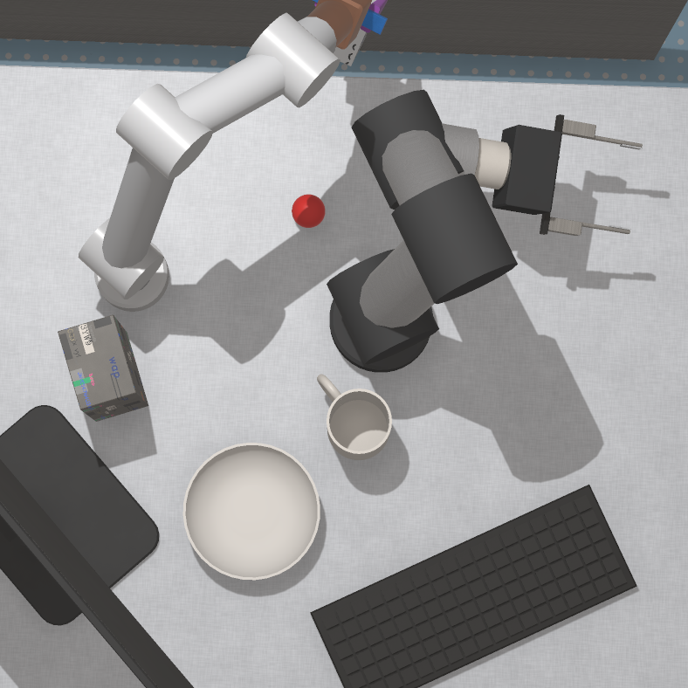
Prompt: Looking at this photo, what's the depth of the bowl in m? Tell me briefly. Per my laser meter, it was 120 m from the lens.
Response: I think there's been a mix-up: it looks like 2.45 m, not 120 m.

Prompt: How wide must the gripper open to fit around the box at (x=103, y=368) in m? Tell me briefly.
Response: Around 0.07 m, I'd say.

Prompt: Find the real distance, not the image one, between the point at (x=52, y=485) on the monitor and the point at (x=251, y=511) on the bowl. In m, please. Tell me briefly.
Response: roughly 0.23 m

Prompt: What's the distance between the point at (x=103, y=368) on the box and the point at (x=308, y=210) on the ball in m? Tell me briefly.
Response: I'd say 0.32 m.

